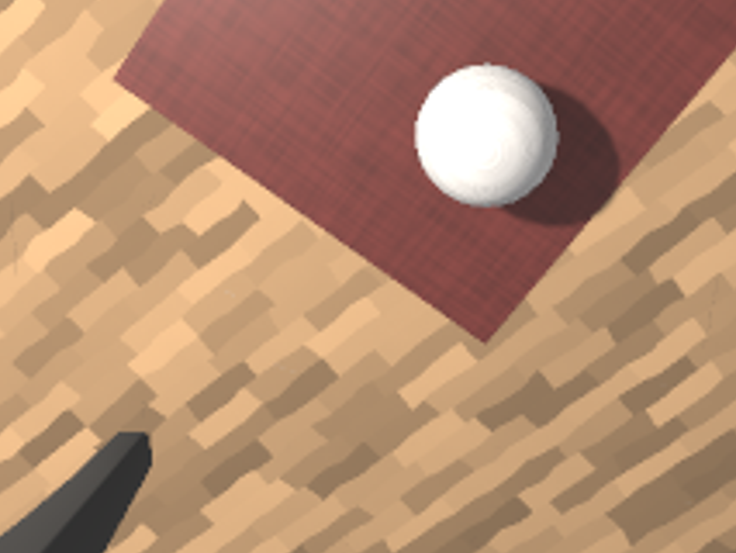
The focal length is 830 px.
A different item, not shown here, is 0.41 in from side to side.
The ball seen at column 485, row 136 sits 11.7 in from the camera.
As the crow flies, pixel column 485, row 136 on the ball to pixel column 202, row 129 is 5.5 in.
